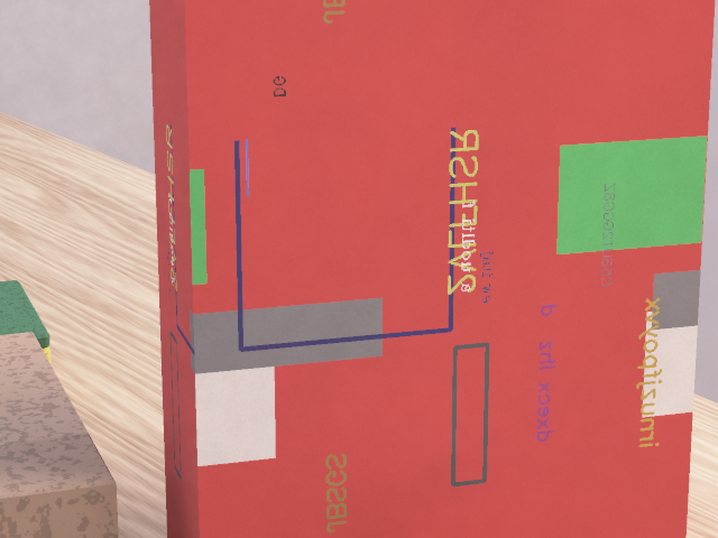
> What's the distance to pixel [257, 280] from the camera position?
22.3 inches
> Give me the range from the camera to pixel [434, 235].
22.8 inches
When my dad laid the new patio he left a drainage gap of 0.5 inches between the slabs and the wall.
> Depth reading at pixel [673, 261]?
23.8 inches
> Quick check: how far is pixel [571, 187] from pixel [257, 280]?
4.2 inches
